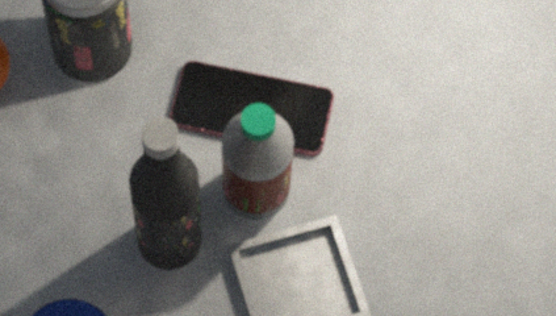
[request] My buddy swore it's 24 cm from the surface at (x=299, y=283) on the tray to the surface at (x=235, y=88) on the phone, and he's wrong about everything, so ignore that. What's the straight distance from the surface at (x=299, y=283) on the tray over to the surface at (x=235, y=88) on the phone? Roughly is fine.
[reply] 20 cm
